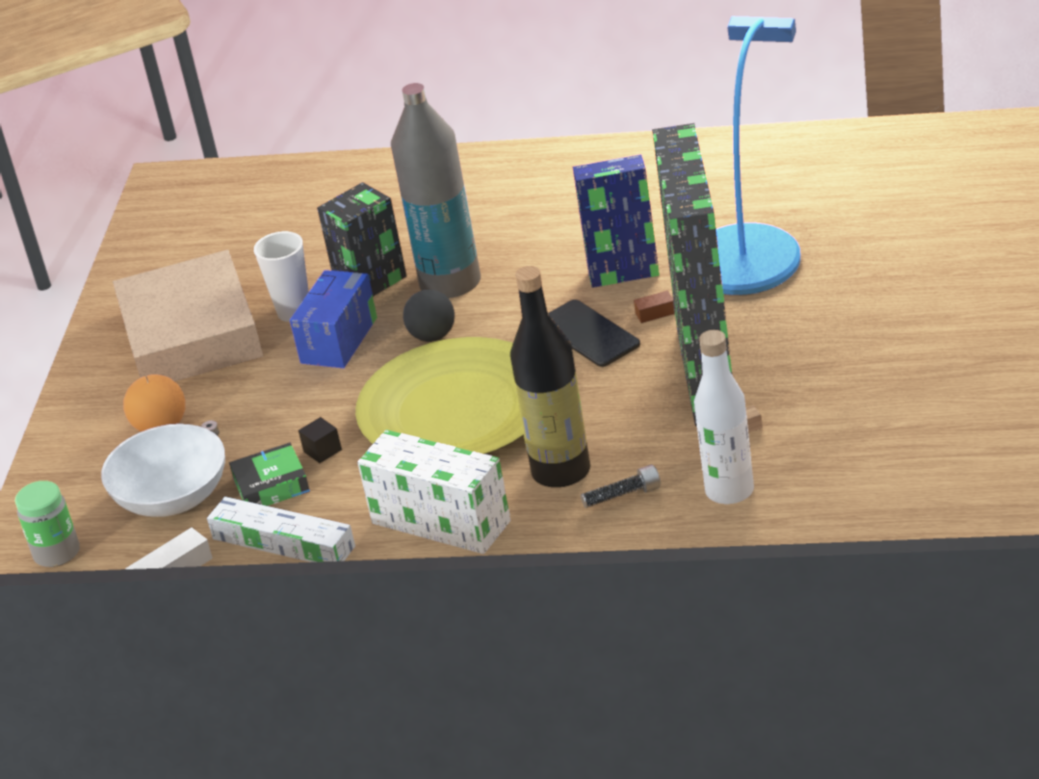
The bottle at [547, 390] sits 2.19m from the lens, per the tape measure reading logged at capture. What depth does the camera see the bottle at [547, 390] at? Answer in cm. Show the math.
Depth ≈ 219.0 cm (from the question)
So the depth is 219.0 cm.
